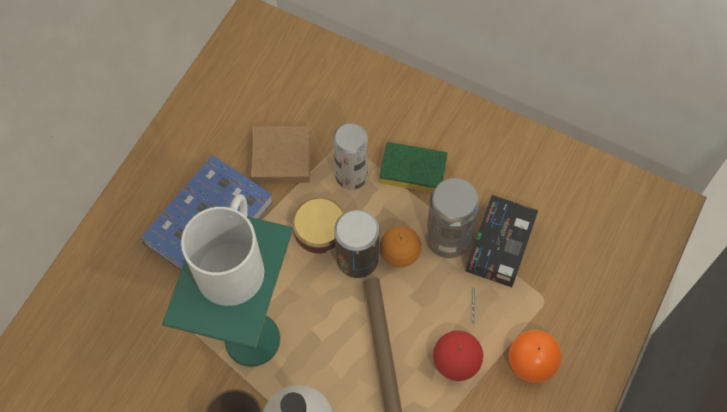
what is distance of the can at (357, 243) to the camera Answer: Roughly 1.46 m.
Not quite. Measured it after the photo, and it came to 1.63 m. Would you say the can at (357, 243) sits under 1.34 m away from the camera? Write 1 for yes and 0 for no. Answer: 0
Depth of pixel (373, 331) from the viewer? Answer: Roughly 1.69 m.
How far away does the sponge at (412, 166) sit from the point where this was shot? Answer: Roughly 1.81 m.
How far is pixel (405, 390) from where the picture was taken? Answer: Roughly 1.67 m.
